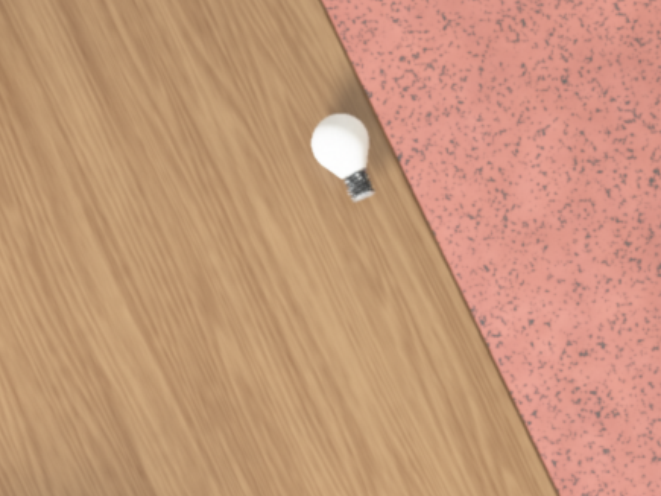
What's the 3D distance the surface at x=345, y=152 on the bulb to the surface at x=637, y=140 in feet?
2.4
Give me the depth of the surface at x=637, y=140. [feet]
6.3
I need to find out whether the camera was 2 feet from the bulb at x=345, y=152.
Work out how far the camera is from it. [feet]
4
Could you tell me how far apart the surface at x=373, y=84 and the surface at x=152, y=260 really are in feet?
2.3
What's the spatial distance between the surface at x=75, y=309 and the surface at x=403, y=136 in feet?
2.3
